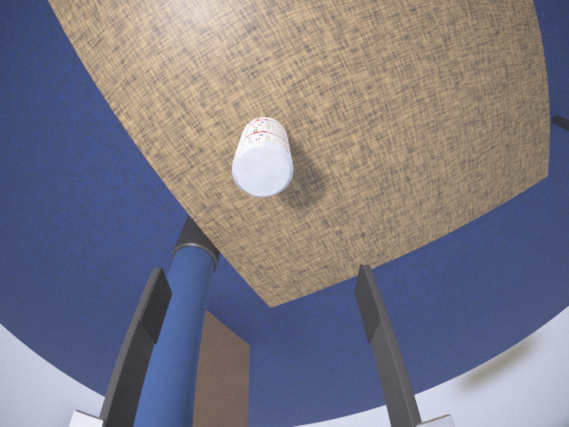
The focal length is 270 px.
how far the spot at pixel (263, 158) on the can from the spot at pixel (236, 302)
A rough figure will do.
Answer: About 151 cm, straight-line.
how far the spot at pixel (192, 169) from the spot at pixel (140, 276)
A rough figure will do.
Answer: It comes to 137 cm.
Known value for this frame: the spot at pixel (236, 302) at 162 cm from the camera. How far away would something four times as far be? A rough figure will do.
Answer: That would be 648 cm.
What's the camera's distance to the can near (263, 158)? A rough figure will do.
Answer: 28 cm.
